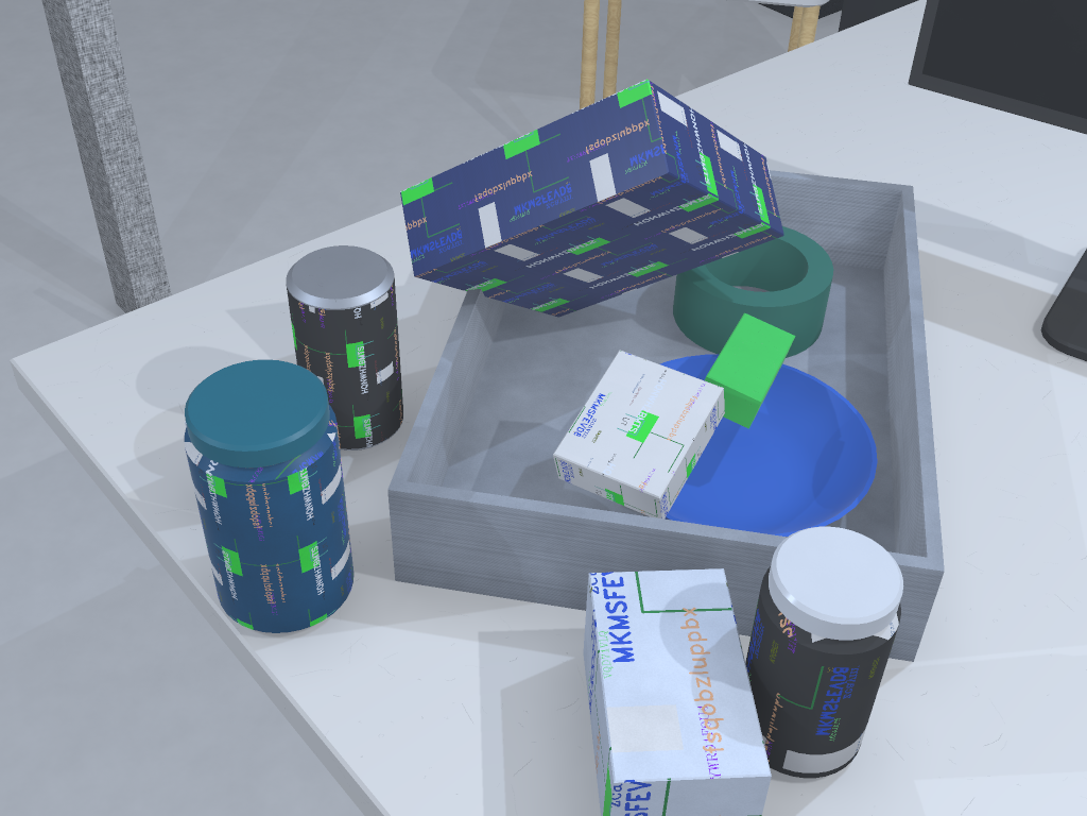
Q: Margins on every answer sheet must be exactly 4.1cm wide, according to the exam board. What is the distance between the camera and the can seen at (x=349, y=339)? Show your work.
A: True span ≈ 13.3 cm
Endpoints: (335, 246), (363, 449)
Span in the image = √((363 - 335)² + (449 - 246)²) = 205 px
Focal length ≈ 1250 px
Distance = focal length · true span / span in the image = 1250 · 13.3 / 205 = 81.1 cm
